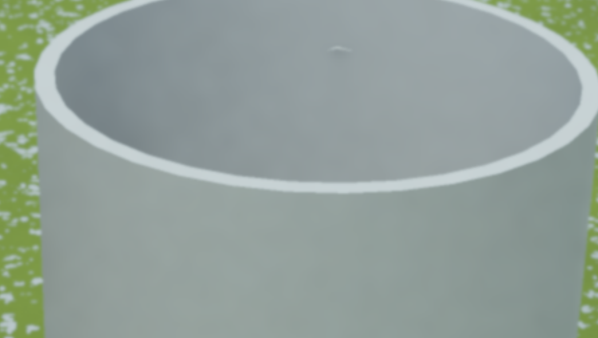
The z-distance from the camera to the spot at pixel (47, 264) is 27.6 cm.
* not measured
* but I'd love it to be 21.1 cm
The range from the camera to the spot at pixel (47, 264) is 27.6 cm.
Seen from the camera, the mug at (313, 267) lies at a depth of 24.3 cm.
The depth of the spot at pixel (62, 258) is 26.8 cm.
